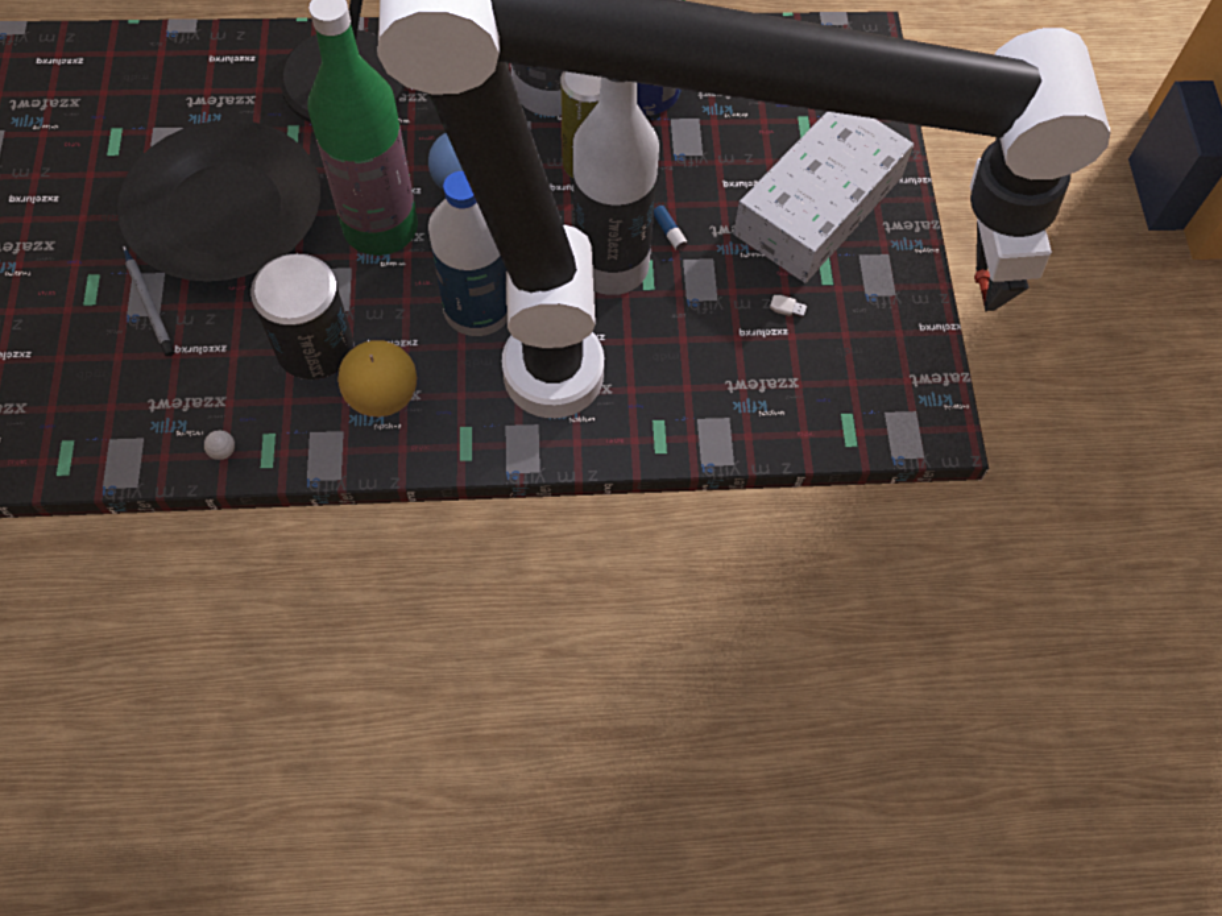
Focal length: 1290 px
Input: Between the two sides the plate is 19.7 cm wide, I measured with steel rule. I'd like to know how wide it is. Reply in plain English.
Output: Based on your figure, 19.7 cm.
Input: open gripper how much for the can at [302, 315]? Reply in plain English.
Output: 7.1 cm
